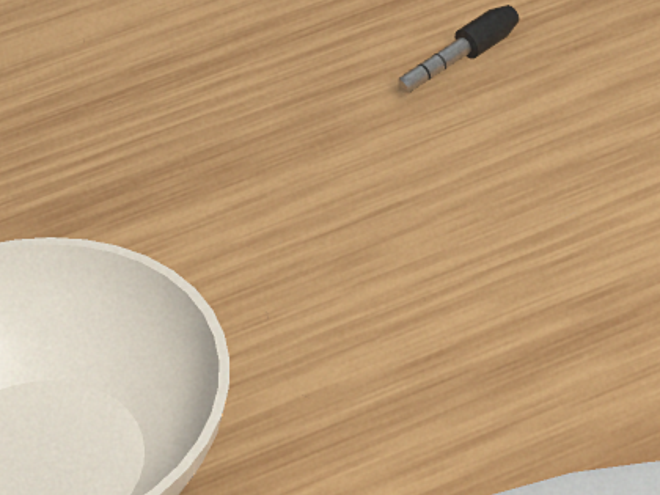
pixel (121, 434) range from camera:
27.5 inches
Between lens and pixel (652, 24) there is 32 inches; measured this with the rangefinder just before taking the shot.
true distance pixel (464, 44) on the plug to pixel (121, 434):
7.7 inches
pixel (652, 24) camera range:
32 inches
